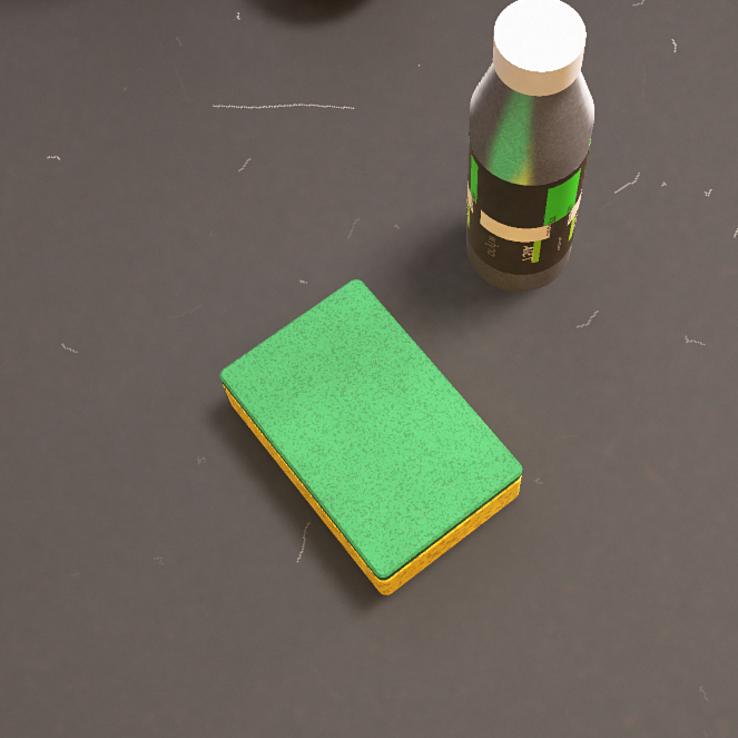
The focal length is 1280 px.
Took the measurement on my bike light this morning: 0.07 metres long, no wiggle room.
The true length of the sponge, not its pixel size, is 0.11 metres.
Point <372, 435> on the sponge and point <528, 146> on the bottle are 0.12 metres apart.
